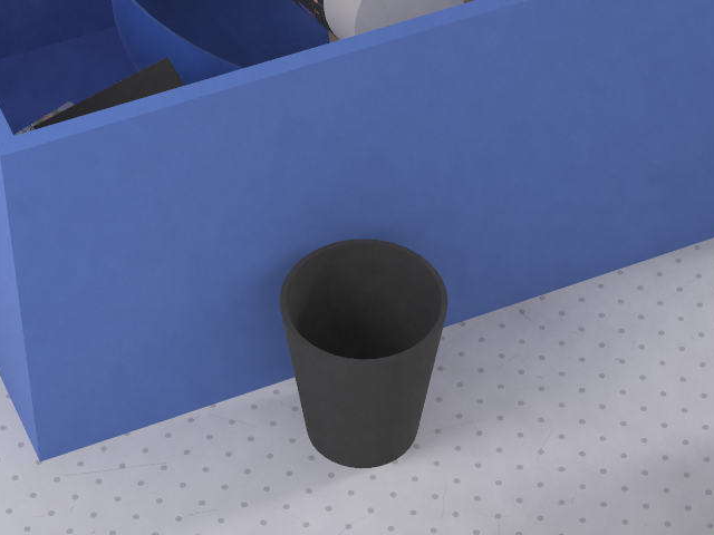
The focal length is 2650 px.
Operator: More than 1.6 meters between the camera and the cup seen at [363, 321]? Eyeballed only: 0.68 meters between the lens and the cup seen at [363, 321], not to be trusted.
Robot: no
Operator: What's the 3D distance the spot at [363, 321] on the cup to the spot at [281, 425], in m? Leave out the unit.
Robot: 0.07
